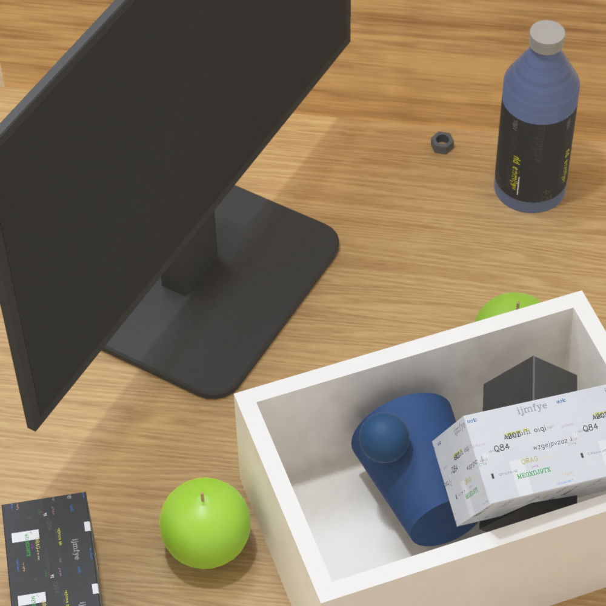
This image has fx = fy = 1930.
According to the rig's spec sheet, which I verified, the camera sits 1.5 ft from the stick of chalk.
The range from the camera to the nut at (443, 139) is 6.1 ft.
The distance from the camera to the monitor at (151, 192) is 5.1 ft.
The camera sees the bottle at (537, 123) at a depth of 5.6 ft.
